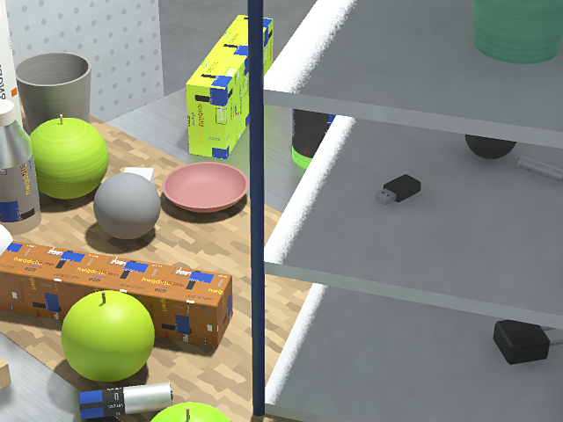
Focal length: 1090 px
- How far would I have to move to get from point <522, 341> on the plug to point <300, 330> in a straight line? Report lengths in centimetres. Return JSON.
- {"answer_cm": 18.3}
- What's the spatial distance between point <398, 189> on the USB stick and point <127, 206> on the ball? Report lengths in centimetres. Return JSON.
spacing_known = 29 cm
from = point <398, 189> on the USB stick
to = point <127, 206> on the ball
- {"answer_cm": 29}
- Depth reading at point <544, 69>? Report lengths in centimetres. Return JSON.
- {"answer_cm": 72}
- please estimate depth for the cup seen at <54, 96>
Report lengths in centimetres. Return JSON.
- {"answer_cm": 111.3}
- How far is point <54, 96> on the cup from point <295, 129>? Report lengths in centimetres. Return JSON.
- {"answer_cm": 25.1}
